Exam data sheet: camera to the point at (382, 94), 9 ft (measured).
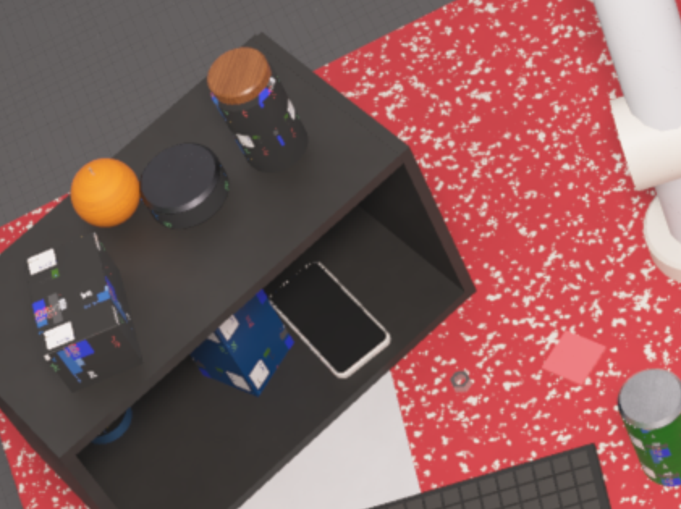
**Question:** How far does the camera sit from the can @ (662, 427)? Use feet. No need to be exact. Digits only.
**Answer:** 7

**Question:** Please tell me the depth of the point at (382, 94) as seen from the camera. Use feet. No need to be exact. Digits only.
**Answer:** 9

